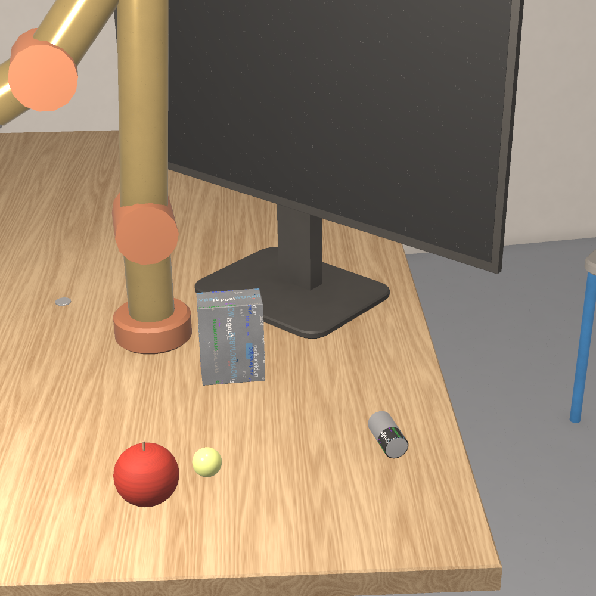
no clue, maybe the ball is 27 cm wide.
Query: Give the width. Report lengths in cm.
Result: 2.8 cm
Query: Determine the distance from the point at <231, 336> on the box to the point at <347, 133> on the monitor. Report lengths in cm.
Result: 27.5 cm
